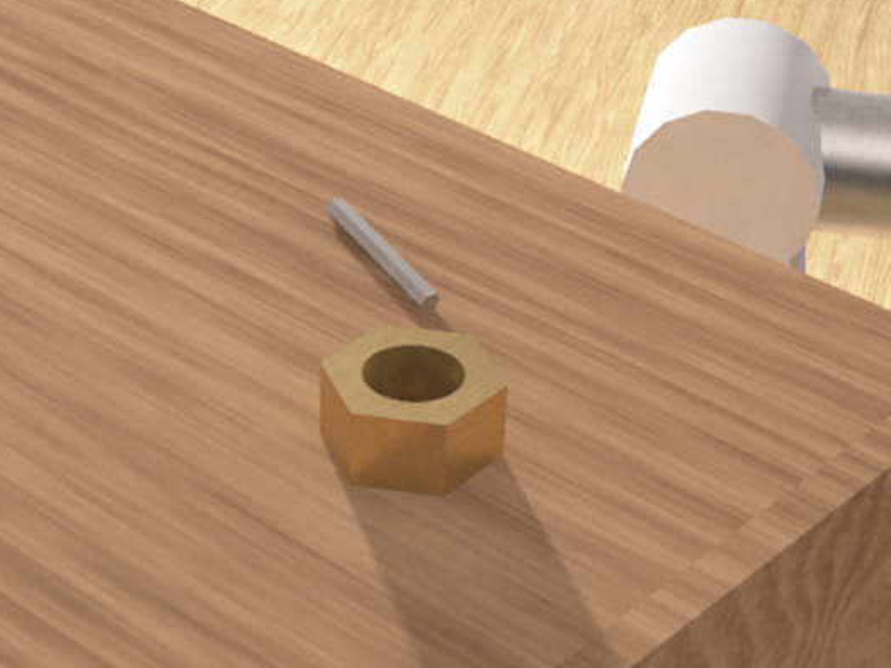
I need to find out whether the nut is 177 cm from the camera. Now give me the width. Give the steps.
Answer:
Depth ≈ 50.0 cm
Edge pixels: (321, 399), (503, 421)
Apparent size = √((503 − 321)² + (421 − 399)²) = 183 px
Focal length ≈ 2570 px
Actual size = depth × apparent size ÷ focal length = 50.0 × 183 ÷ 2570 = 3.6 cm
